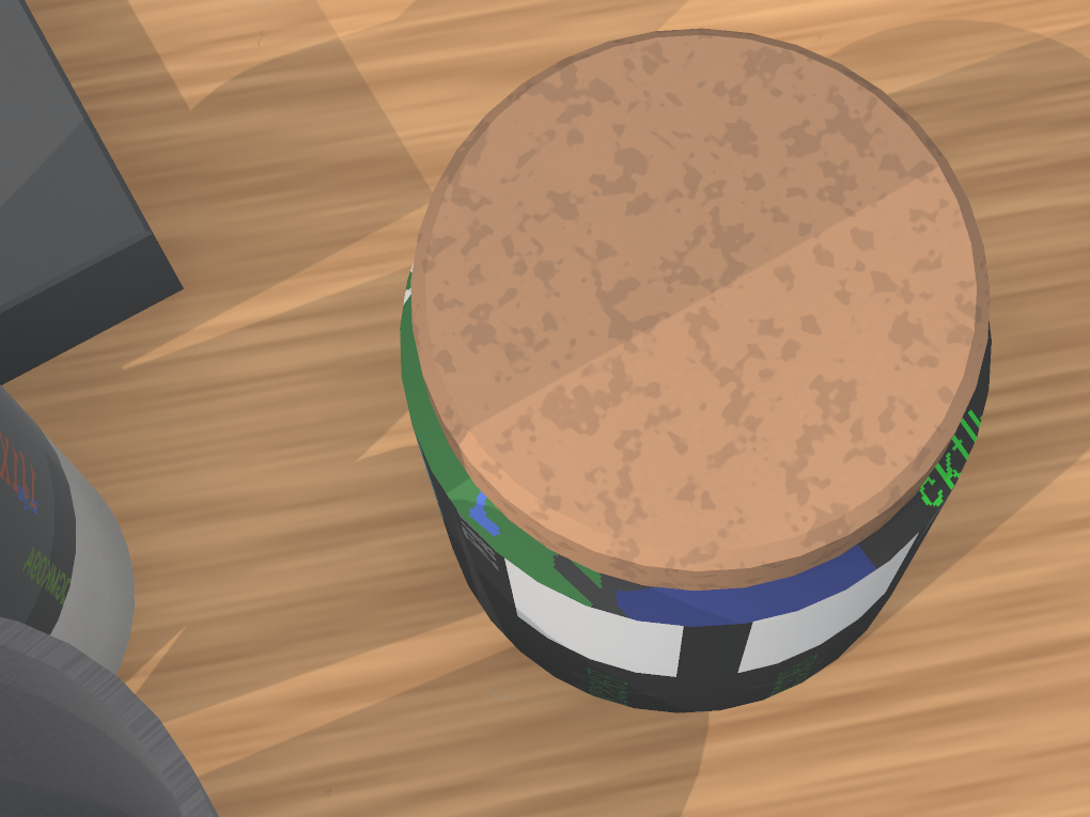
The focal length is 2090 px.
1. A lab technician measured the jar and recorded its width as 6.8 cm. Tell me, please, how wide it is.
According to the information above, 6.8 cm.
